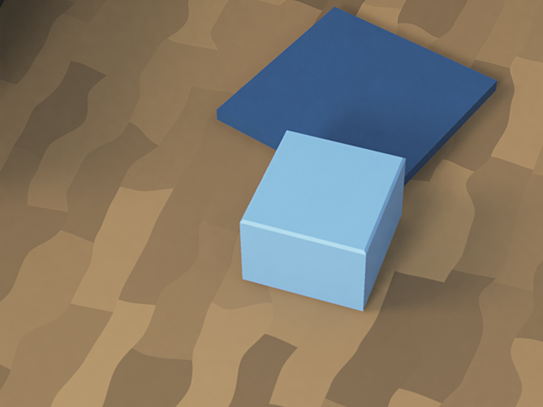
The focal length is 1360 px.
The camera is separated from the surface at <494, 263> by 54.3 centimetres.
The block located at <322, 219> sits 51.3 centimetres from the camera.
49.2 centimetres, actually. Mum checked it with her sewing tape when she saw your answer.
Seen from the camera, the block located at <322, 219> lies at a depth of 49.2 centimetres.
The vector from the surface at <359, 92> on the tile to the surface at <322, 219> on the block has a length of 10.5 centimetres.
